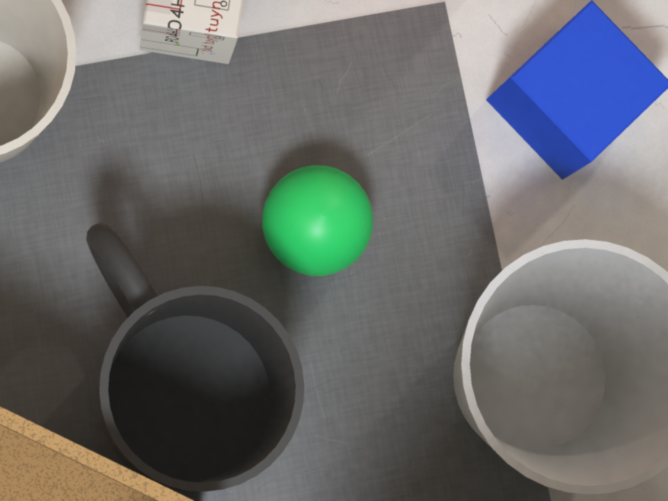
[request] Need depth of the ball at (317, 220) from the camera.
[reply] 685 mm
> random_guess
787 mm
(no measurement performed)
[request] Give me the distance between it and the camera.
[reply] 685 mm
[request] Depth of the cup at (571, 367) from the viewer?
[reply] 725 mm
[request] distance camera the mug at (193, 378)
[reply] 713 mm
